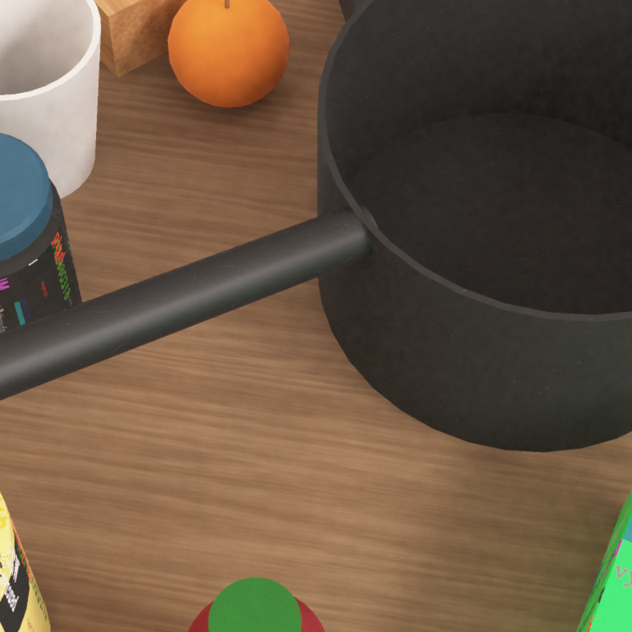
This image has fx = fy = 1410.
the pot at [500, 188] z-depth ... 27.3 inches
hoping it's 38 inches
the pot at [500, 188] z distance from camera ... 27.3 inches
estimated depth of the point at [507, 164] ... 27.6 inches
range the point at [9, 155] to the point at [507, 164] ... 10.1 inches
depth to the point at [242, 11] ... 26.8 inches
